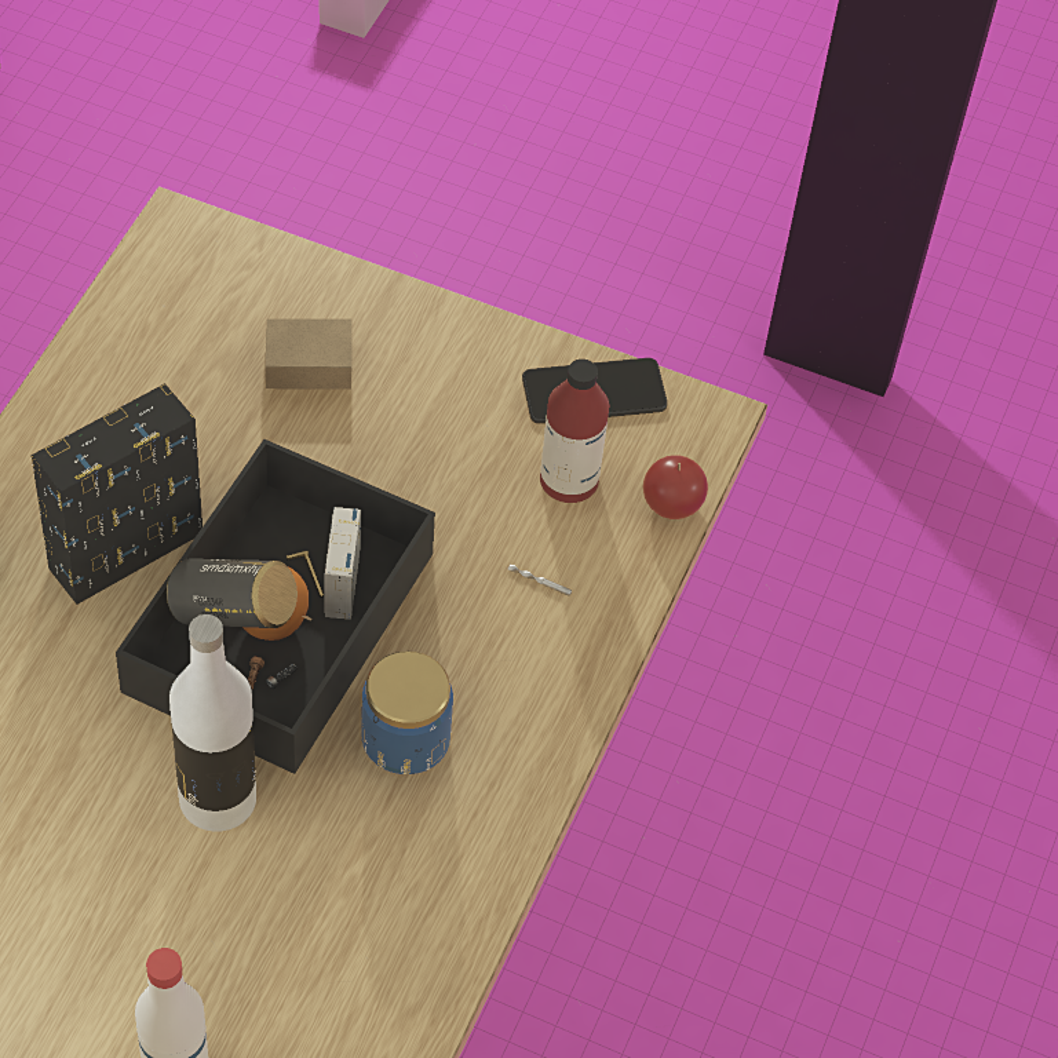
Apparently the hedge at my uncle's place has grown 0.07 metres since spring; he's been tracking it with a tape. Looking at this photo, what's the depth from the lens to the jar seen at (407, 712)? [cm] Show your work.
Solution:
Real size ≈ 12.1 cm
Opposite edges: (404, 773), (409, 652)
Apparent size = √((409 - 404)² + (773 - 652)²) = 121 px
Focal length ≈ 2610 px
Distance = focal length × real size / apparent size = 2610 × 12.1 / 121 = 261.0 cm
